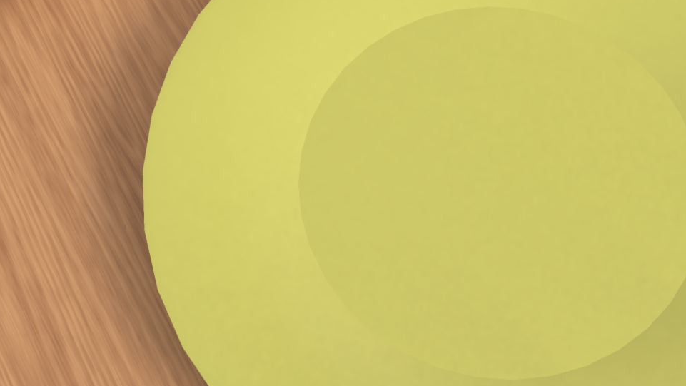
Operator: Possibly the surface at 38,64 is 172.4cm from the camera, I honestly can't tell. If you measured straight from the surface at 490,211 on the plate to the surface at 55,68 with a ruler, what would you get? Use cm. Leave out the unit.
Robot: 16.5
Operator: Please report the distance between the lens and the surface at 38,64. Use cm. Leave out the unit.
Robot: 38.3
